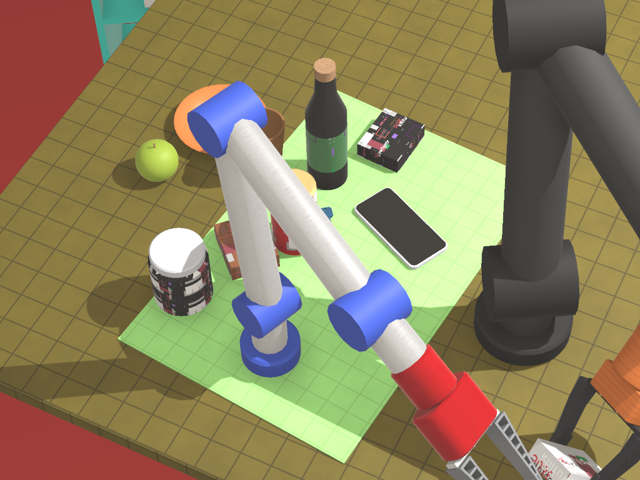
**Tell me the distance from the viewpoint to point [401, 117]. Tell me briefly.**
The depth of point [401, 117] is 2.19 metres.

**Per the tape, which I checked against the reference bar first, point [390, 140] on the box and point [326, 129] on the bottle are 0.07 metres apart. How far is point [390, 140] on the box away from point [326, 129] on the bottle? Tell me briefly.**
Between point [390, 140] on the box and point [326, 129] on the bottle, the distance is 0.07 metres.

